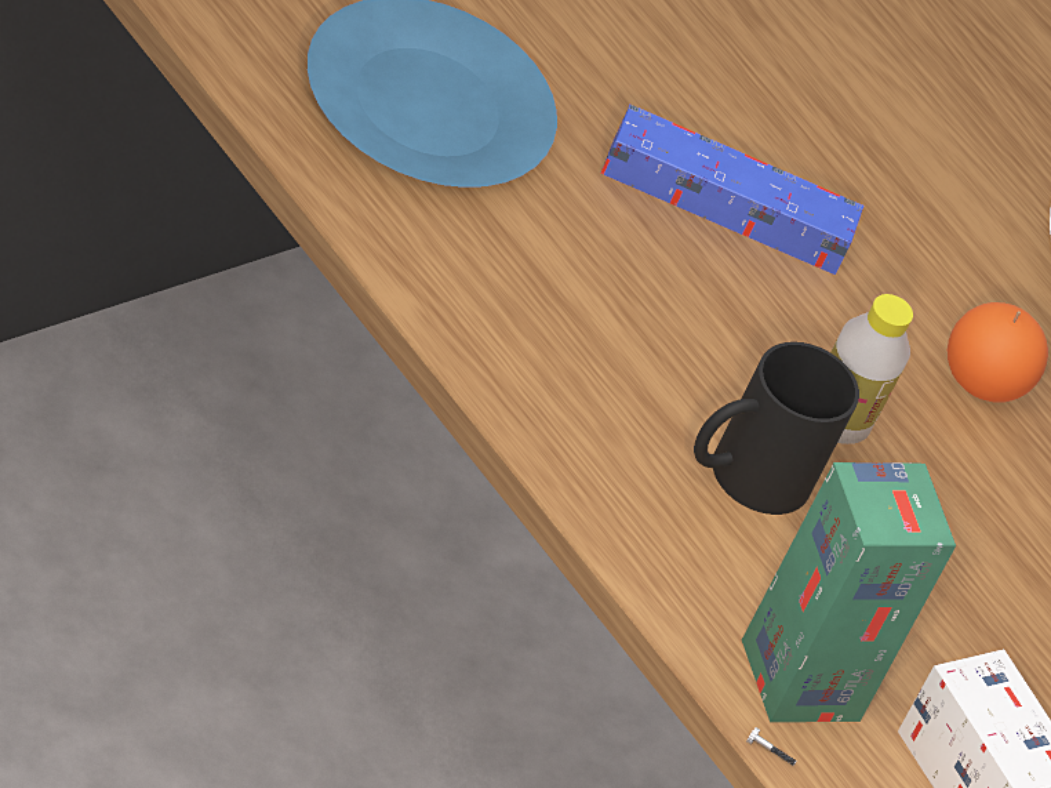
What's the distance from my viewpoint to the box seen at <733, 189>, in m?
4.93 m

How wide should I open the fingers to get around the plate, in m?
0.19 m

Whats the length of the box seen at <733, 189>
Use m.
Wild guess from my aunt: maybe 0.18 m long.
0.19 m

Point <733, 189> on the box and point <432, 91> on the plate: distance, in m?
0.23 m

